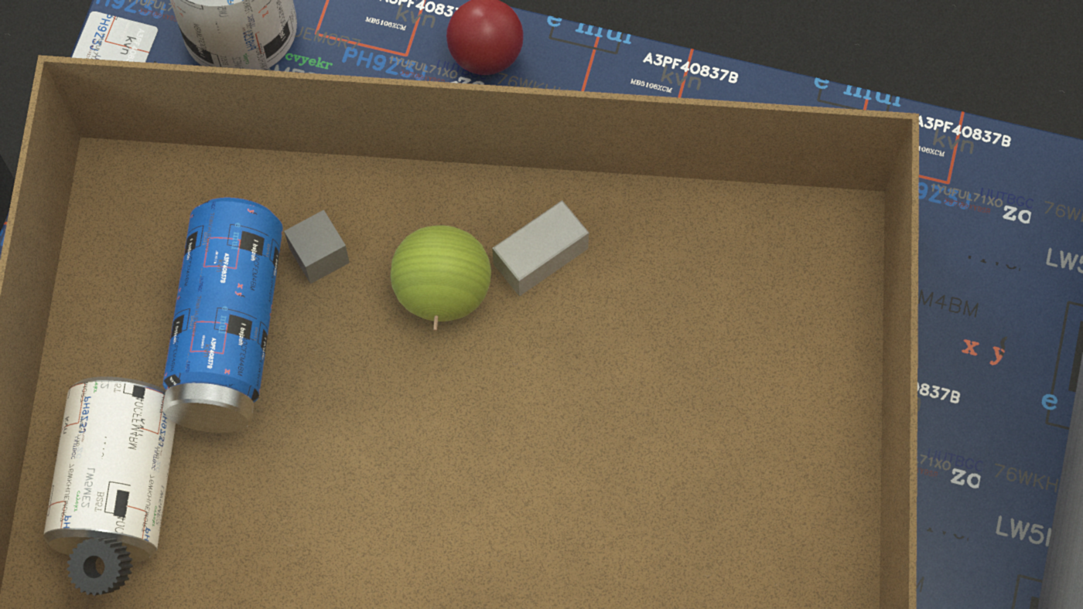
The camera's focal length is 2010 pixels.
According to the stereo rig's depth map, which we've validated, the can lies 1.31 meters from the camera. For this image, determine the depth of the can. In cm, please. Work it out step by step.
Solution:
Depth ≈ 131.0 cm (your figure)
Answer: 131.0 cm
